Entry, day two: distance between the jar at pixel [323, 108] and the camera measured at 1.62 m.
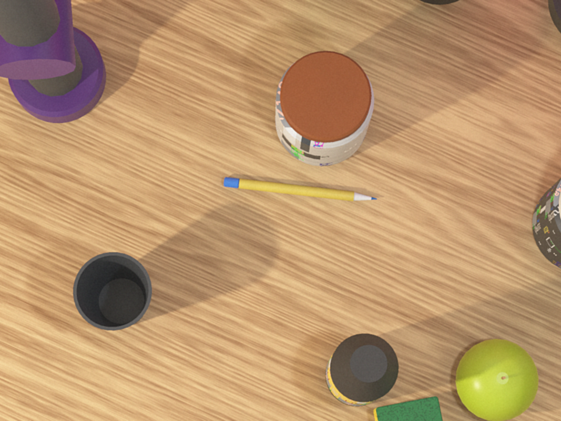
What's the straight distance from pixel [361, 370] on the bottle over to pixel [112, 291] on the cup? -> 0.34 m
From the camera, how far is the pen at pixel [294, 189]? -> 1.73 m
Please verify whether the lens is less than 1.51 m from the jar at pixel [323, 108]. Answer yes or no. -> No
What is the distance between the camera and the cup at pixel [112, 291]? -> 1.72 m
